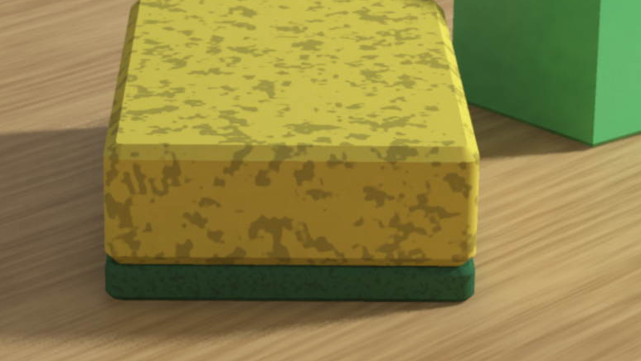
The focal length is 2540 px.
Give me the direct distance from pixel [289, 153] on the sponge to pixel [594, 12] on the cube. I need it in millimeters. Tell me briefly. Estimated: 98 mm.
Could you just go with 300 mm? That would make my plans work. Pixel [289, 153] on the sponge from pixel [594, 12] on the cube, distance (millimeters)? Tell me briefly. Estimated: 98 mm.
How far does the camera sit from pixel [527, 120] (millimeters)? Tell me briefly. The camera is 500 mm from pixel [527, 120].
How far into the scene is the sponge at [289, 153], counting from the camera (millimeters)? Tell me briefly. Depth: 404 mm.
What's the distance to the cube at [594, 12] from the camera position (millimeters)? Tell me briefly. About 479 mm from the camera.
